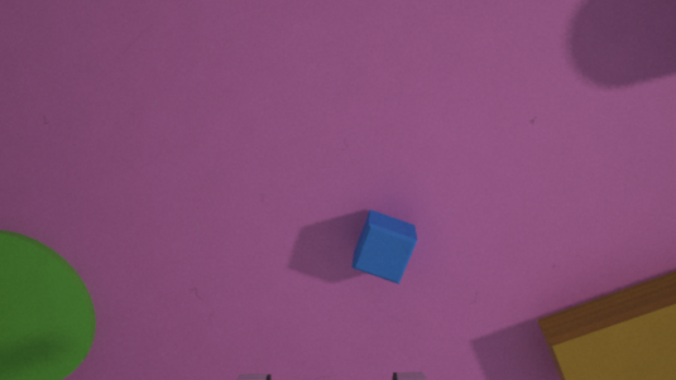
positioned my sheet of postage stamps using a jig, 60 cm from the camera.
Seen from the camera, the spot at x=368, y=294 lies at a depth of 23.3 cm.
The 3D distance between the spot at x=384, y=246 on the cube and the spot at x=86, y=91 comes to 14.5 cm.
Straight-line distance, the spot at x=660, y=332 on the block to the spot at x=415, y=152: 12.9 cm.
